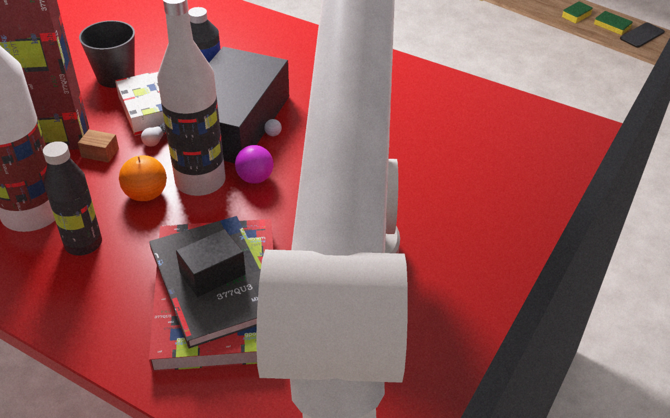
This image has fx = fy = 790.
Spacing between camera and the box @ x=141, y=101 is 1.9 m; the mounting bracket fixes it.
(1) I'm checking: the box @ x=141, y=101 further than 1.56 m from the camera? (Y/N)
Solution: Y
